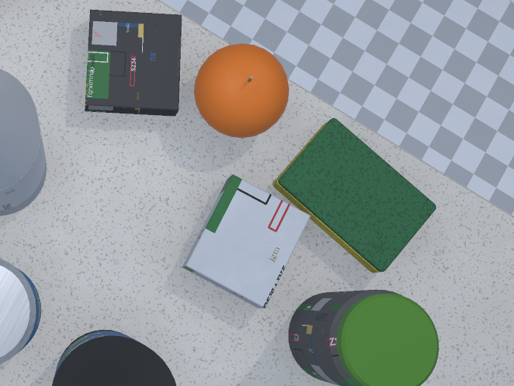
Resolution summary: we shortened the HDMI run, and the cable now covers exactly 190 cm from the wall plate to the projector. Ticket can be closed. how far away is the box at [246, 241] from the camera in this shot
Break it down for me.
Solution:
Real size ≈ 7.0 cm
Edges: (205, 220), (287, 262)
Size in the image = √((287 − 205)² + (262 − 220)²) = 92 px
Focal length ≈ 950 px
Distance = focal length × real size / size in the image = 950 × 7.0 / 92 = 72.3 cm
